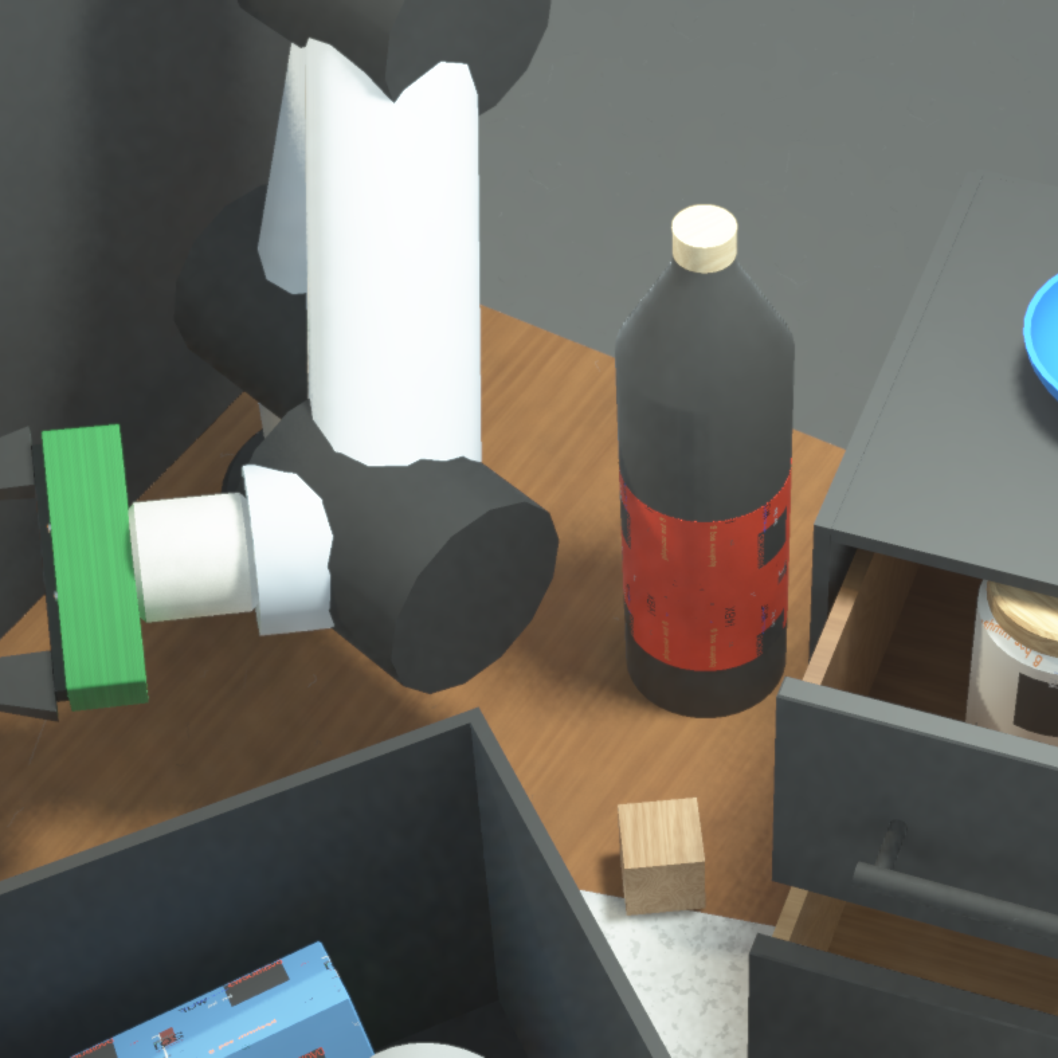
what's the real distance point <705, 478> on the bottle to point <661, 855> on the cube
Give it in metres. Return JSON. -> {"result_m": 0.19}
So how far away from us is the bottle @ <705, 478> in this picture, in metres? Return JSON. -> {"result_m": 1.38}
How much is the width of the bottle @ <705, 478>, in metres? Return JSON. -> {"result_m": 0.09}
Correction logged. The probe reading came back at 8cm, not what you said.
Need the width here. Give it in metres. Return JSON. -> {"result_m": 0.08}
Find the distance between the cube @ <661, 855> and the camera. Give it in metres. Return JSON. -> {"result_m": 1.31}
